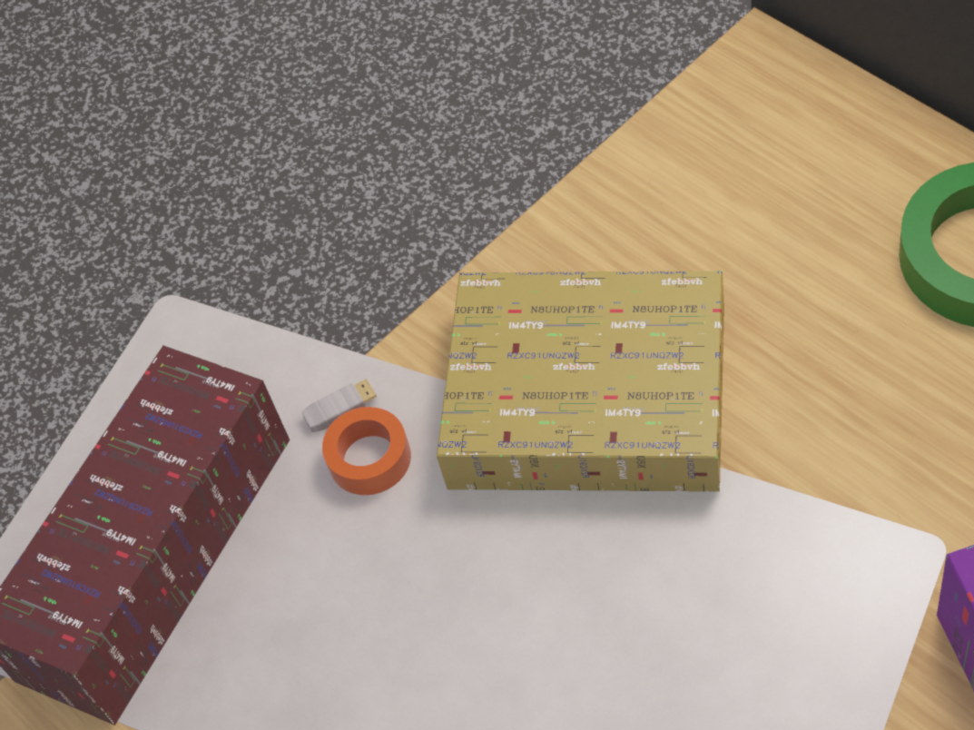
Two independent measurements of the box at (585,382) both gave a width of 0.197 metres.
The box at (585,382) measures 0.197 metres across.
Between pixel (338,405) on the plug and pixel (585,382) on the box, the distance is 0.192 metres.
